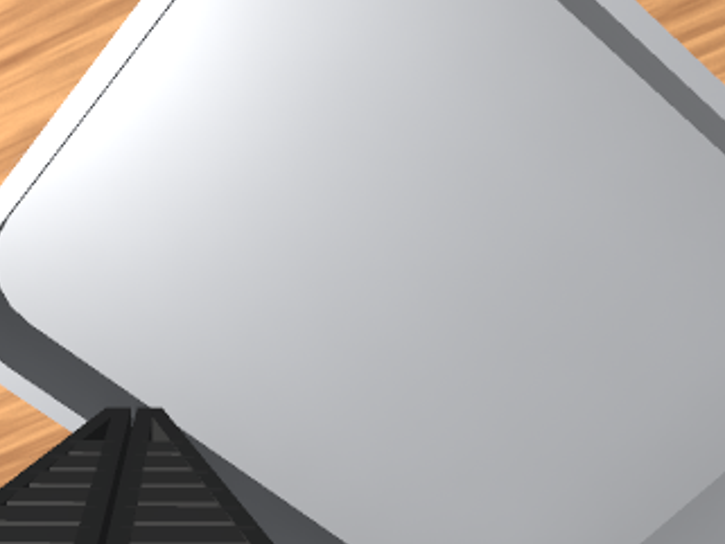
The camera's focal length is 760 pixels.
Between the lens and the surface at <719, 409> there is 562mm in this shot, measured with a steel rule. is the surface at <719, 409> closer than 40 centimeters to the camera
no
